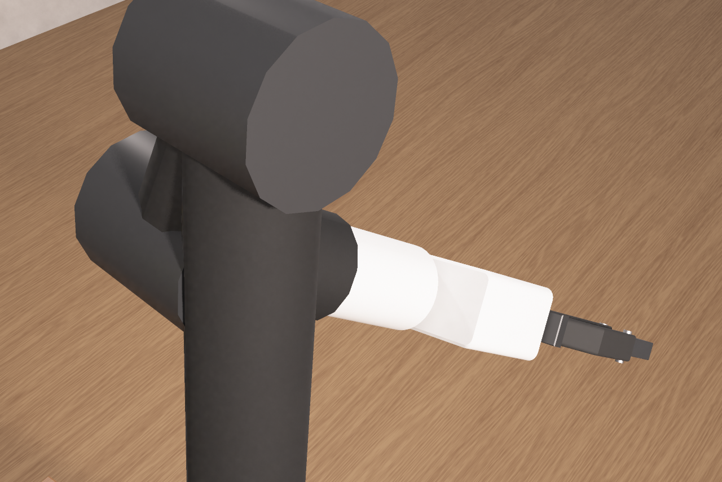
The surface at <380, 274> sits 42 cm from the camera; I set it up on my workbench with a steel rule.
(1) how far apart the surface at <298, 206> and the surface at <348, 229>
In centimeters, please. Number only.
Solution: 11.3
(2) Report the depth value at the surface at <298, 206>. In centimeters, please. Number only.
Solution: 29.8
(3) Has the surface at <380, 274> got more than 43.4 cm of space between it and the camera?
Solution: No
